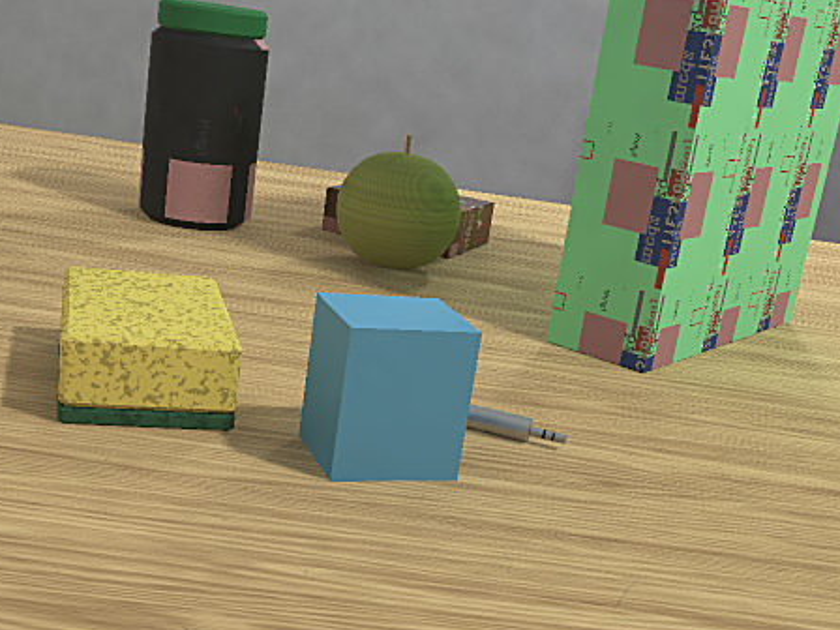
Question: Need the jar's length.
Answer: 4.9 inches

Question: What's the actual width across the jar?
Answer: 2.6 inches

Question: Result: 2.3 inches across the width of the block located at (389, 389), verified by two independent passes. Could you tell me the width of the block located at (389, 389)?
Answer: 2.3 inches

